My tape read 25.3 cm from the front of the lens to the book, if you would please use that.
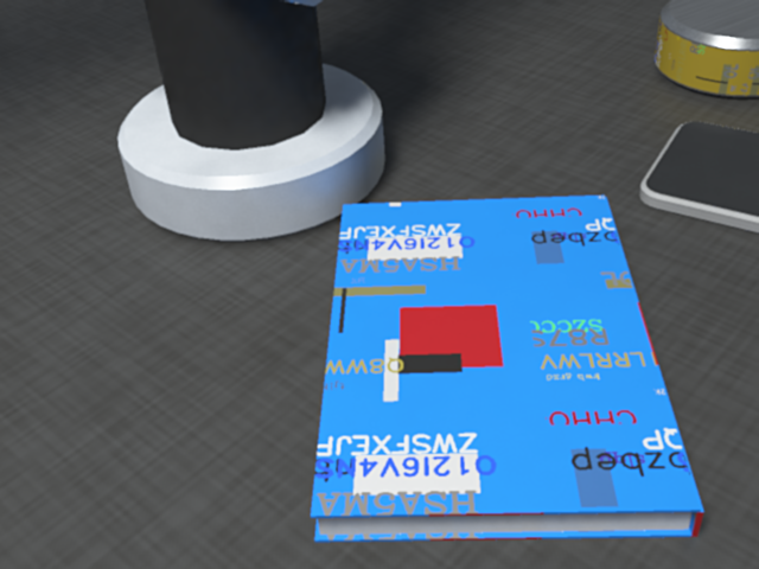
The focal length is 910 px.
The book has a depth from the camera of 25.3 cm.
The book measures 9.3 cm across.
